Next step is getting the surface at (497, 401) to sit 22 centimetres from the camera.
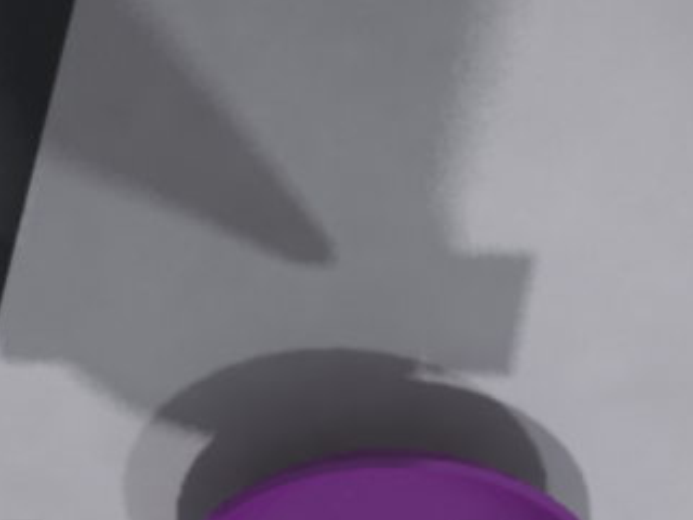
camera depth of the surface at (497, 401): 18.5 centimetres
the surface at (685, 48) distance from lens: 14.1 centimetres
